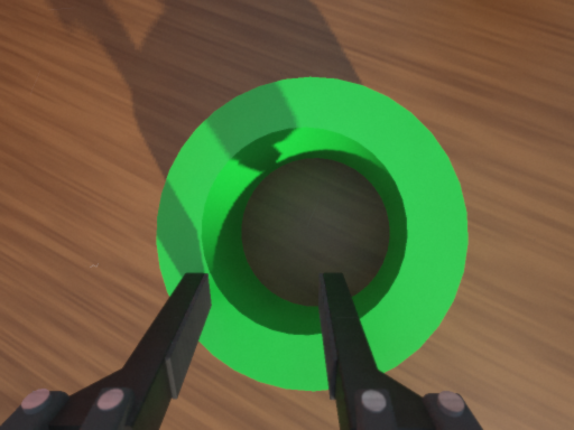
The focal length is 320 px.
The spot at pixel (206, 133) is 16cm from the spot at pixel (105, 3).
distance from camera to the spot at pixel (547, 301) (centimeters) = 16
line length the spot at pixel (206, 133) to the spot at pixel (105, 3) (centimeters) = 16
